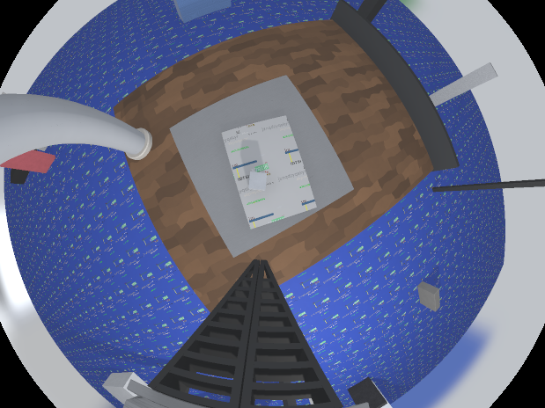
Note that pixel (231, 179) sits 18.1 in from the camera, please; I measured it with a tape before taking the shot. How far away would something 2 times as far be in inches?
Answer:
36.2 in
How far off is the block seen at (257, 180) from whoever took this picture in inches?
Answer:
16.4 in
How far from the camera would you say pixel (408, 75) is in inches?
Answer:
16.3 in
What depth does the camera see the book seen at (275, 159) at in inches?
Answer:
18.1 in
